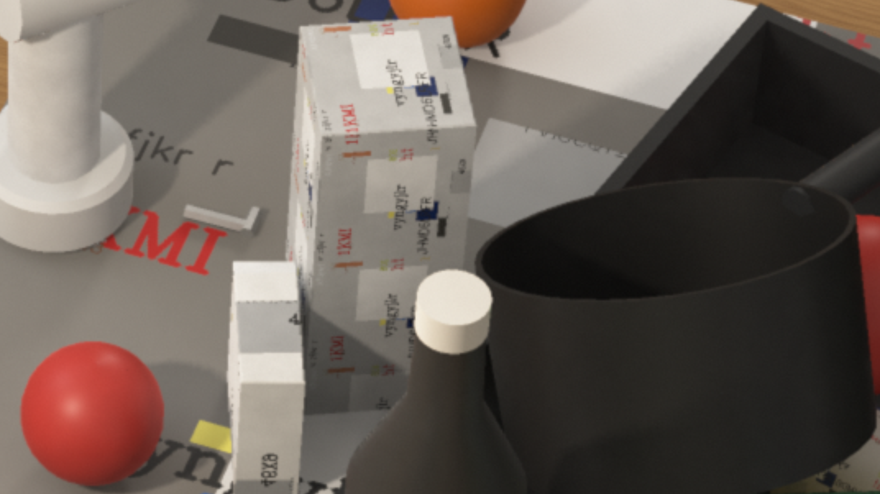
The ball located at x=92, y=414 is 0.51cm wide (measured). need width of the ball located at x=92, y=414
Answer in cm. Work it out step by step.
0.51cm can't be right, so I'll go by the picture.
Depth ≈ 231.0 cm
Opposite edges: (42, 464), (143, 363)
Size in the image = √((143 − 42)² + (464 − 363)²) = 143 px
Focal length ≈ 5030 px
Physical size = depth × size in the image ÷ focal length = 231.0 × 143 ÷ 5030 = 6.6 cm
